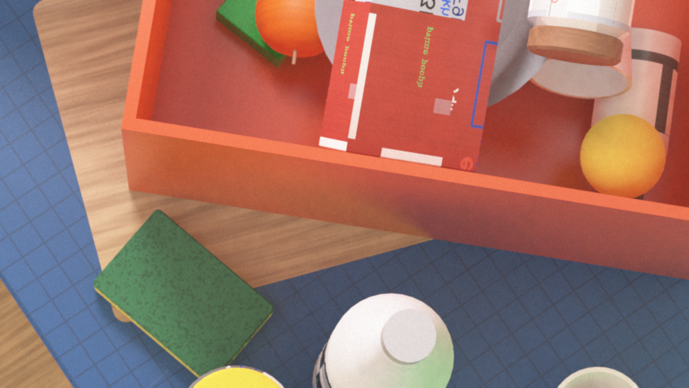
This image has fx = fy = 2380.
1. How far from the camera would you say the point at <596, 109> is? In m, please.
1.64 m
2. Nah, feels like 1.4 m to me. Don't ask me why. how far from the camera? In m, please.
1.64 m
